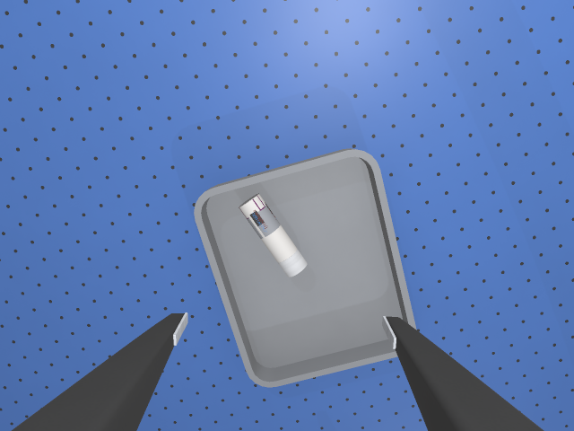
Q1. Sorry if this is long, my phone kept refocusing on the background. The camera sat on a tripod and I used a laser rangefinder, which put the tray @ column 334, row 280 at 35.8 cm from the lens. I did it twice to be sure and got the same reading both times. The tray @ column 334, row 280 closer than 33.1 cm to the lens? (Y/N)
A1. N

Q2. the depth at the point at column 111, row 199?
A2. 34.5 cm

